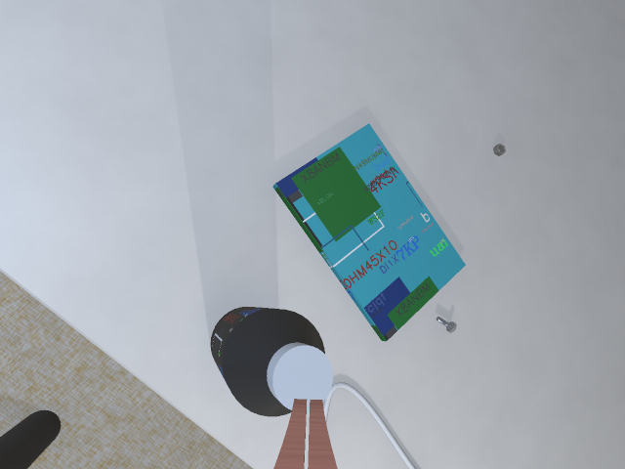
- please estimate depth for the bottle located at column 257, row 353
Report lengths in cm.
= 20.1
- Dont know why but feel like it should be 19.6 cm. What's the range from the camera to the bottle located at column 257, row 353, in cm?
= 20.1
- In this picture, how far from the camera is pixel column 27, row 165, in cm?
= 30.7
